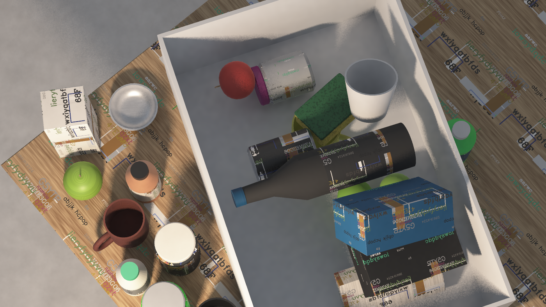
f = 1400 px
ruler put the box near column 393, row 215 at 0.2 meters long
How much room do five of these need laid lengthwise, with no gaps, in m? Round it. 1 meter
